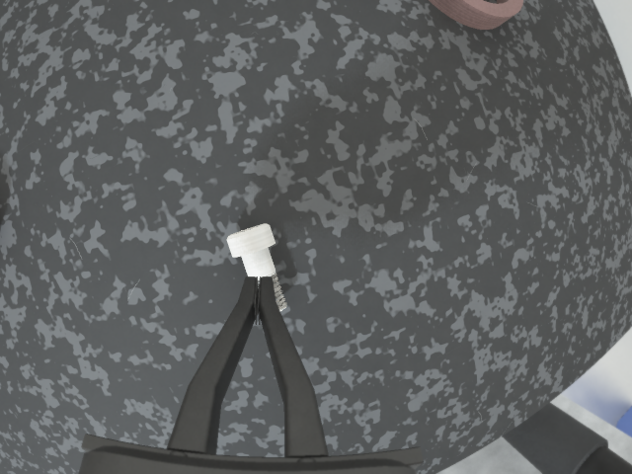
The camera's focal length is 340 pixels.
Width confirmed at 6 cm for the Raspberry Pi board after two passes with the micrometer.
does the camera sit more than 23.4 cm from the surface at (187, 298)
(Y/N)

N.

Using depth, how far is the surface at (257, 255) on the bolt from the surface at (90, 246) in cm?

~10.8 cm.

